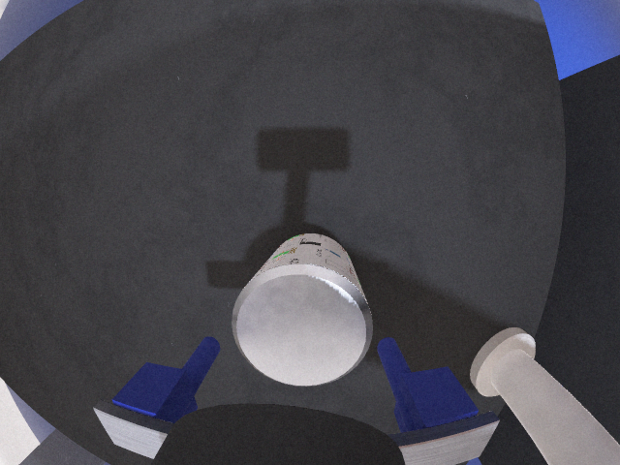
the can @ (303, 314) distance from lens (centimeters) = 12.5
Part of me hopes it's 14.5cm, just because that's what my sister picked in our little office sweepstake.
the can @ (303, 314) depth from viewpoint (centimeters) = 12.5
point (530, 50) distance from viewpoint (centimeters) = 18.6
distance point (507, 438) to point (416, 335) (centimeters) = 56.4
